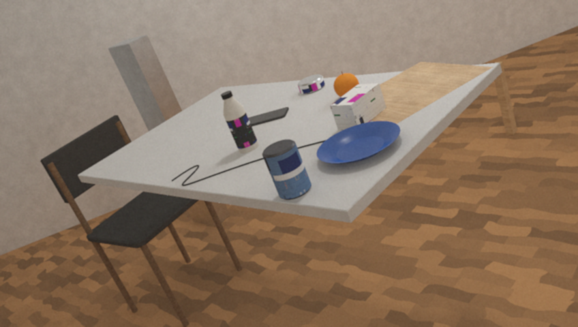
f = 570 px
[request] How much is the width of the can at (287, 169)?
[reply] 72 mm.
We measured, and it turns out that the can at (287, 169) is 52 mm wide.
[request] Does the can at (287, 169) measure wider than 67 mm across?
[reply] No.
